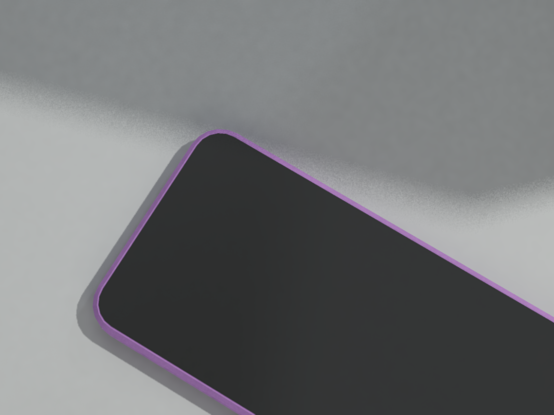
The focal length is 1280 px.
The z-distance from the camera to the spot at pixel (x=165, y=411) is 0.396 meters.
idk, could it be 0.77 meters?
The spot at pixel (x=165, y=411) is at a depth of 0.396 meters.
